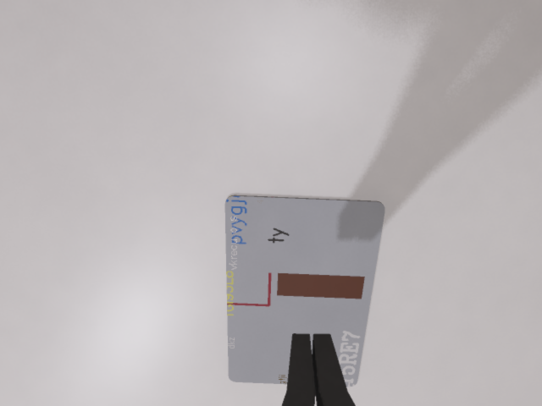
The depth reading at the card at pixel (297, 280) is 15.2 centimetres.
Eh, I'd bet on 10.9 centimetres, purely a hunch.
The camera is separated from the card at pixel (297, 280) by 15.2 centimetres.
